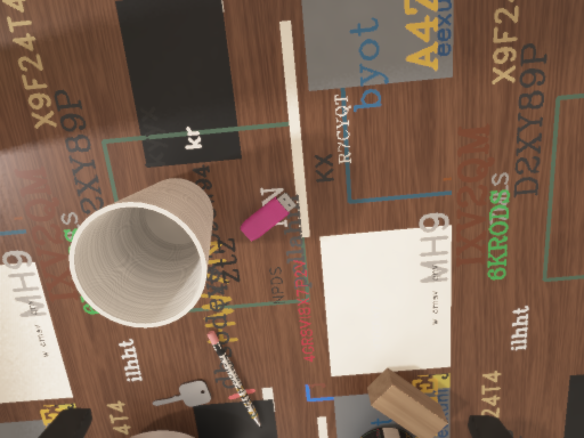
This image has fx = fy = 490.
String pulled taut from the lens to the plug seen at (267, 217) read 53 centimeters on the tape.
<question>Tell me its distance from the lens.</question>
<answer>Based on your figure, 53 centimeters.</answer>
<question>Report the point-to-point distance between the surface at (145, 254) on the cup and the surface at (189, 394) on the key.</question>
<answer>It comes to 21.1 centimeters.</answer>
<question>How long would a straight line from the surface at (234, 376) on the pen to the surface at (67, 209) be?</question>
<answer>Straight line: 27.6 centimeters.</answer>
